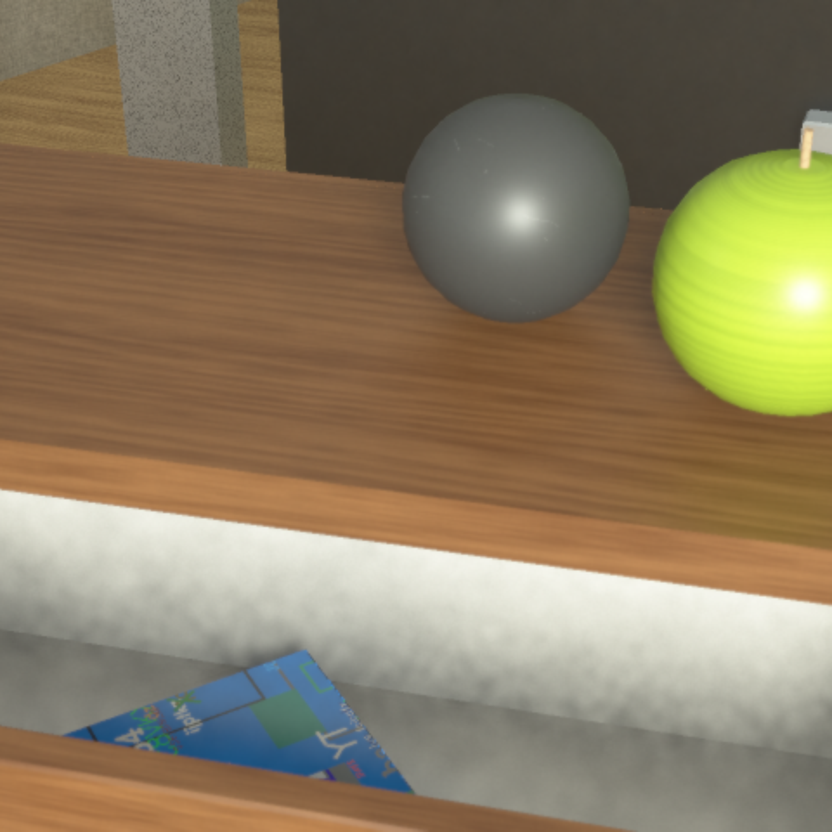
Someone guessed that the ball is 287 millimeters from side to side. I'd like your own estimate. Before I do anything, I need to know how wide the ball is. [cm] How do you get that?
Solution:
Distance from the camera ~ 49.6 cm
Opposite edges: (403, 208), (628, 208)
Apparent size = 628 - 403 = 225 px
Focal length ~ 1740 px
Actual size = distance from the camera * apparent size / focal length = 49.6 * 225 / 1740 = 6.4 cm
